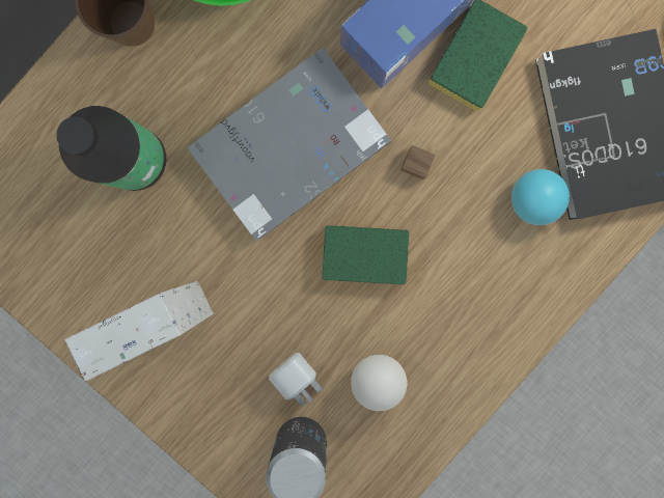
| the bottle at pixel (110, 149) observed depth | 68 centimeters |
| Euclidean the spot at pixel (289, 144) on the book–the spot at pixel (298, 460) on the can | 31 centimeters |
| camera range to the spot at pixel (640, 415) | 176 centimeters |
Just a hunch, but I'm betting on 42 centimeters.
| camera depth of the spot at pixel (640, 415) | 176 centimeters |
